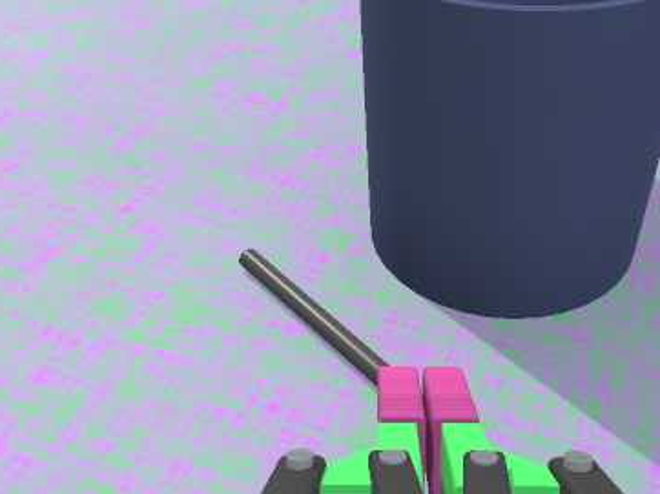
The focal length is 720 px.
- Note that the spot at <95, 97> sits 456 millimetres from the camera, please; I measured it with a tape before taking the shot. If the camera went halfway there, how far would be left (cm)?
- 22.8cm
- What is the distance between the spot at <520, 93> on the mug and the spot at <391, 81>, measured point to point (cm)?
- 4.9cm
